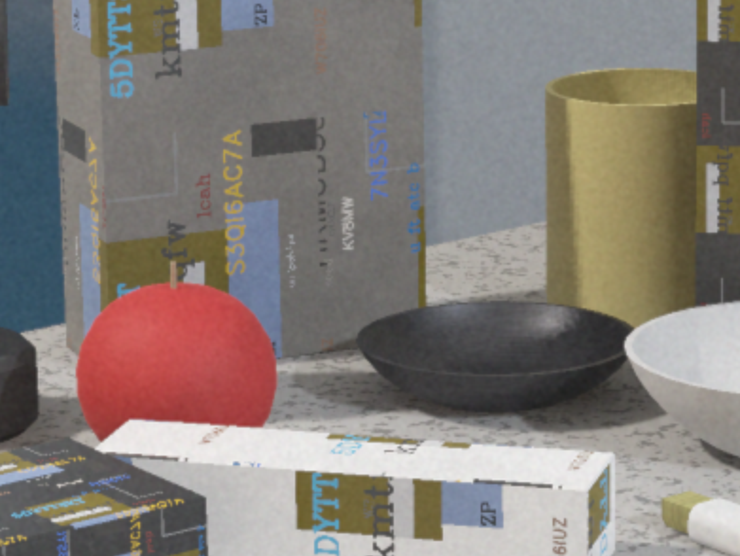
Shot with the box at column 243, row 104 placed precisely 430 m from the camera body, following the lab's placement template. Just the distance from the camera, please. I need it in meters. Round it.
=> About 1.5 m, going by the photo. Is 430 m a typo?
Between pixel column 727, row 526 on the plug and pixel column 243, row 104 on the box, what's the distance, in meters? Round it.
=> 0.3 m
